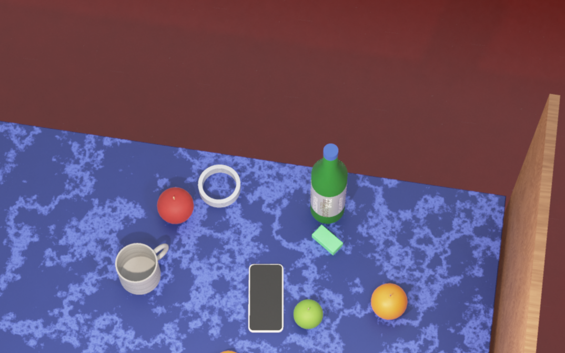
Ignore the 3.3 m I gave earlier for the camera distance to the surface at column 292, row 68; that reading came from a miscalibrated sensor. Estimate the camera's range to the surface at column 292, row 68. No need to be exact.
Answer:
approx. 4 m
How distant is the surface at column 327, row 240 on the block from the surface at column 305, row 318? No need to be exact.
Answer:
approx. 0.2 m
